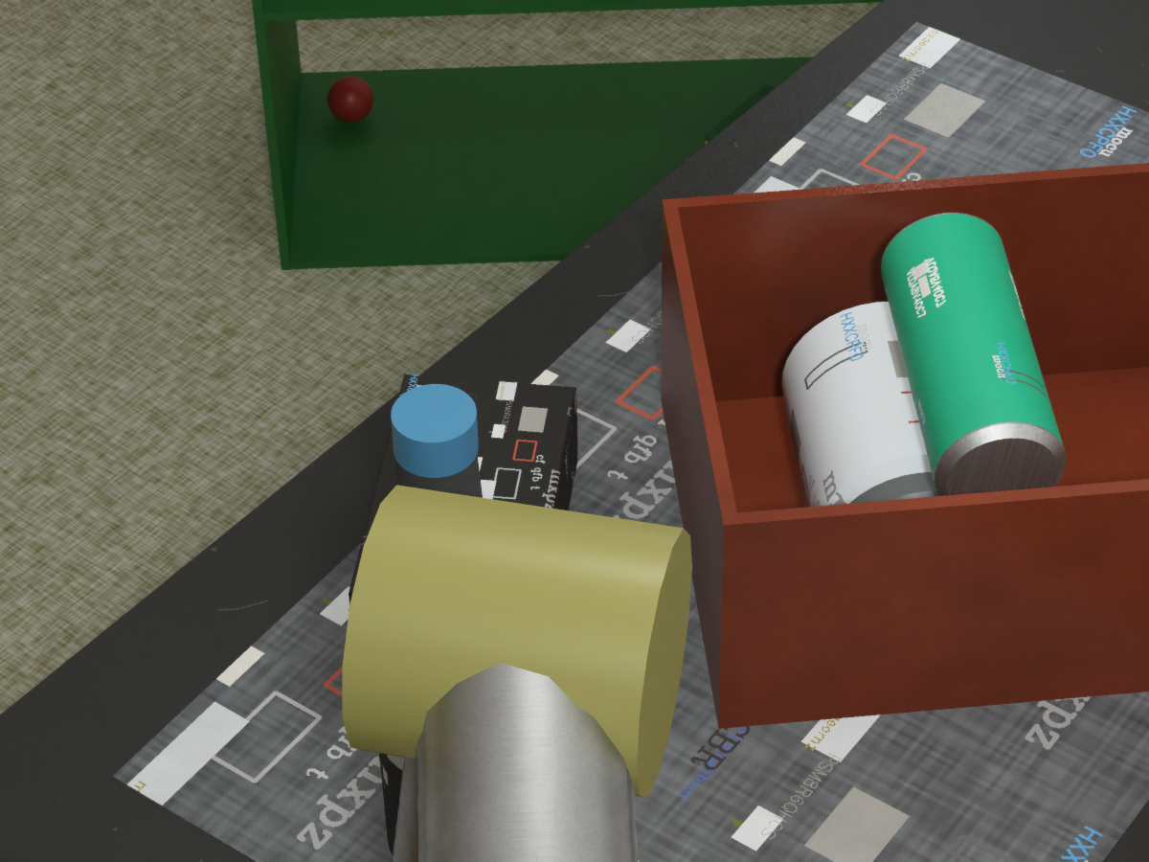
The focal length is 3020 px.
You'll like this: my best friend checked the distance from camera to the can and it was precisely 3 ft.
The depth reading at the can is 3 ft.
